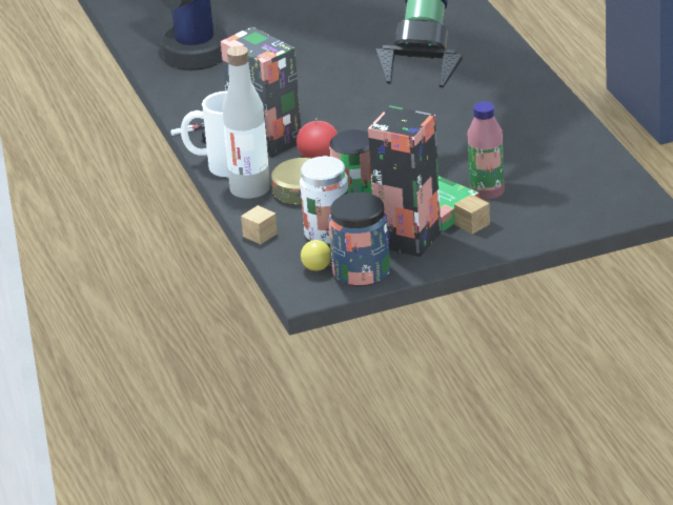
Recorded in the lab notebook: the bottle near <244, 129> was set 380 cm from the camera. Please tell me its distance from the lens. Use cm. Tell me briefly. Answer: The depth at the bottle near <244, 129> is 380 cm.
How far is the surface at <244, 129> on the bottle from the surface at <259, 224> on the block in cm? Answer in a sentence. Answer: The 3D distance between the surface at <244, 129> on the bottle and the surface at <259, 224> on the block comes to 15 cm.
